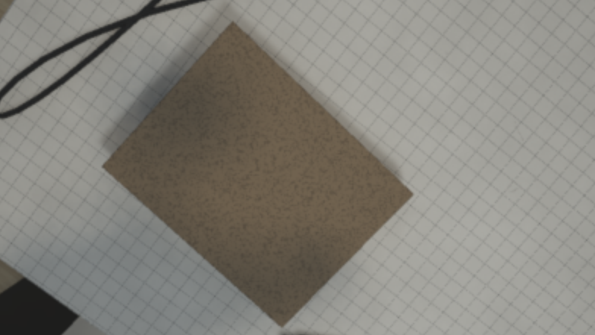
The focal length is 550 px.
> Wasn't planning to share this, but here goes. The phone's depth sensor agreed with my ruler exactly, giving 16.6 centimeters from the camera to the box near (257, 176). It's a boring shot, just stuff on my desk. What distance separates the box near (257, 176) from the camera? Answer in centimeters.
16.6 centimeters
